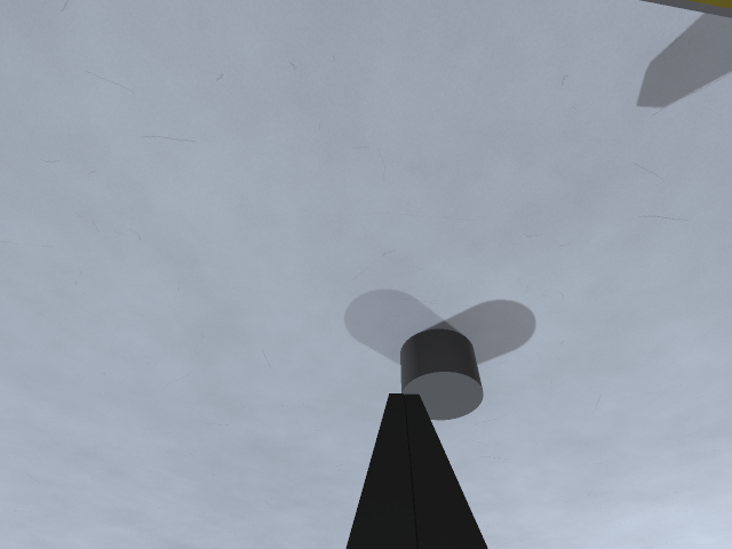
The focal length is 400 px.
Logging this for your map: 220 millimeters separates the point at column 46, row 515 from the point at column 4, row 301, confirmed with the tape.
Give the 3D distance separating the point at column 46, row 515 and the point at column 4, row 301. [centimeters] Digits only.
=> 22
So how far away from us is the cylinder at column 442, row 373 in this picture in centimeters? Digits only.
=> 13.2
